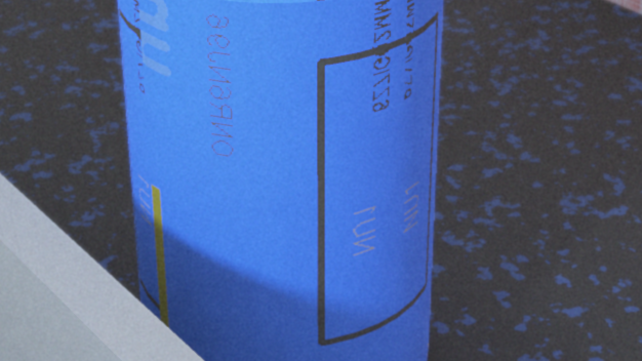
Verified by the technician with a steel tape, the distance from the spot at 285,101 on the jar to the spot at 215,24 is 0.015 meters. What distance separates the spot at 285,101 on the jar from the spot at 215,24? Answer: Based on your figure, 0.015 meters.
